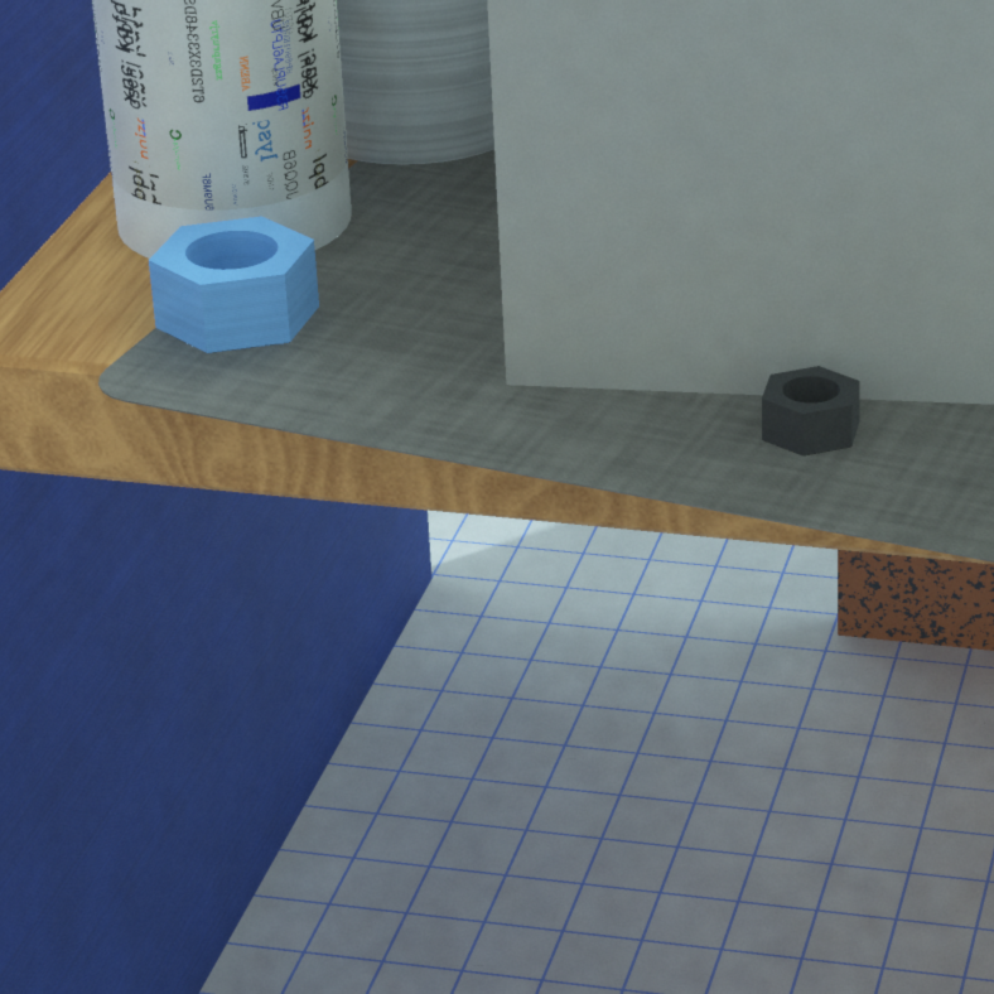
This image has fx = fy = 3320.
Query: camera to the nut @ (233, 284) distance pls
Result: 0.731 meters.
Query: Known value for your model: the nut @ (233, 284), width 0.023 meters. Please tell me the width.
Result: 0.023 meters.
